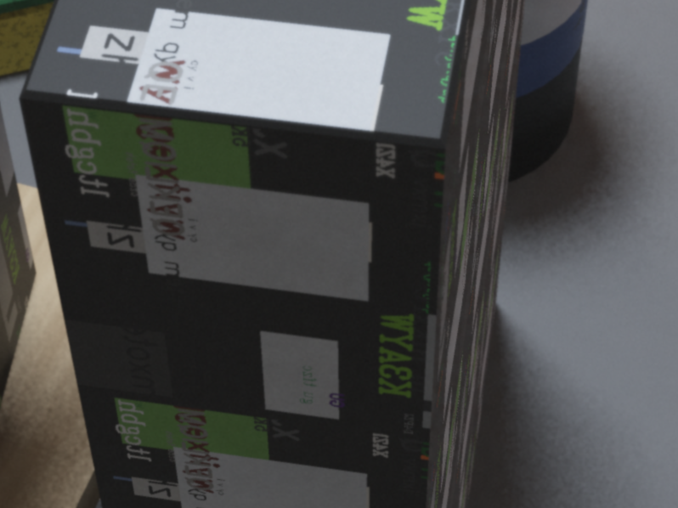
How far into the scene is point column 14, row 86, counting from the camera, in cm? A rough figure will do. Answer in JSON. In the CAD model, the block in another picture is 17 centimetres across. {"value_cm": 63}
